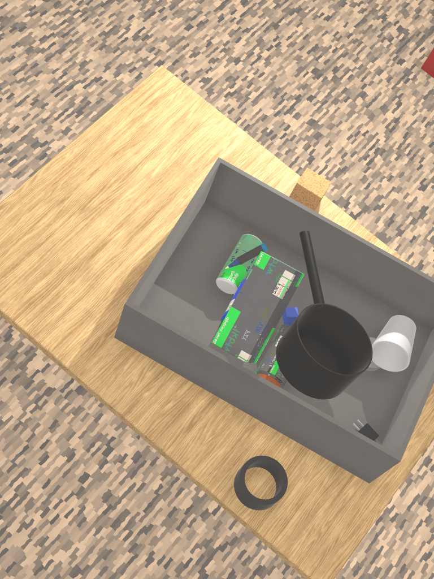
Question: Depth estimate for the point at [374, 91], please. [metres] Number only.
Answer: 3.41

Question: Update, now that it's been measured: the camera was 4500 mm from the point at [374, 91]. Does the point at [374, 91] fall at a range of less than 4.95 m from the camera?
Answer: yes

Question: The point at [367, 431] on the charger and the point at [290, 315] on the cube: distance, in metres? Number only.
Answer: 0.38

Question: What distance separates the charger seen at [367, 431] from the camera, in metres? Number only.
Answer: 2.65

